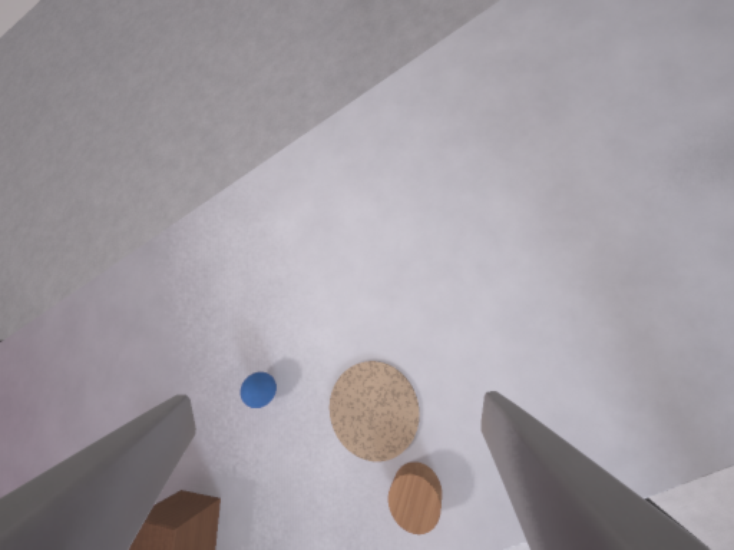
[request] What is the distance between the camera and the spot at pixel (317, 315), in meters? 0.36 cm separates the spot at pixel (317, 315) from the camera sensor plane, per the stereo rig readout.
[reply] I think there's been a mix-up: it looks like 0.356 metres, not 0.36 cm.
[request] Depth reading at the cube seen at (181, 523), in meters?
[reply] 0.295 metres
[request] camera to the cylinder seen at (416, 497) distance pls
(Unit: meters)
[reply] 0.26 metres
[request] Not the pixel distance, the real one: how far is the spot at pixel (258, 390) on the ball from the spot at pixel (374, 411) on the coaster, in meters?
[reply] 0.129 metres
